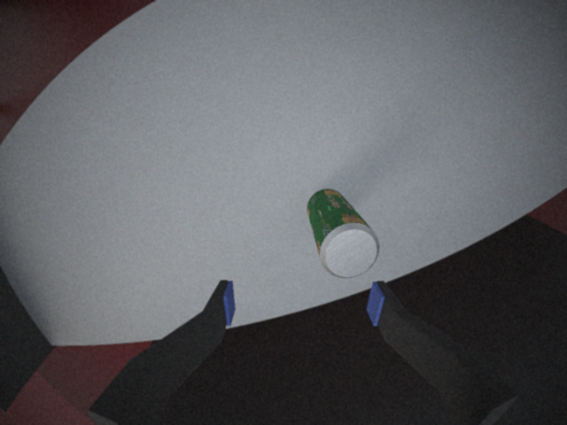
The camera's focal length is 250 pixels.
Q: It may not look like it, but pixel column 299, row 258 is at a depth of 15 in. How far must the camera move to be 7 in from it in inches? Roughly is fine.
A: 8 in.
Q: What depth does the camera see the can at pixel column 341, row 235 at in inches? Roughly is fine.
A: 8 in.
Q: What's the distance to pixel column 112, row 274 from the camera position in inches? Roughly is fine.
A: 16 in.
